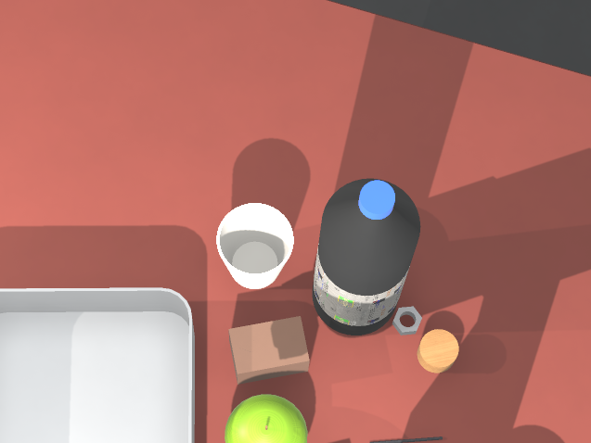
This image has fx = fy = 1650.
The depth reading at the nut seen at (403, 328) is 5.4 feet.
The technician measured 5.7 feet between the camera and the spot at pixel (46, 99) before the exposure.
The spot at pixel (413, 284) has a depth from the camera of 5.5 feet.
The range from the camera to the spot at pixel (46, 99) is 5.7 feet.
